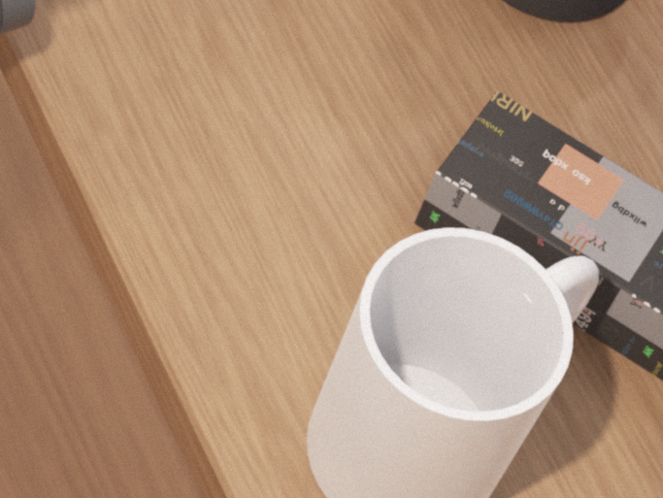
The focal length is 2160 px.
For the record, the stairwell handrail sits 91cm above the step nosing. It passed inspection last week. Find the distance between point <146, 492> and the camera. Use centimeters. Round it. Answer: 155cm.
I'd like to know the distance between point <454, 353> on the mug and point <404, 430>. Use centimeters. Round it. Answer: 9cm.
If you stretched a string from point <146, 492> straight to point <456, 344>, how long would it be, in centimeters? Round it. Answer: 81cm.
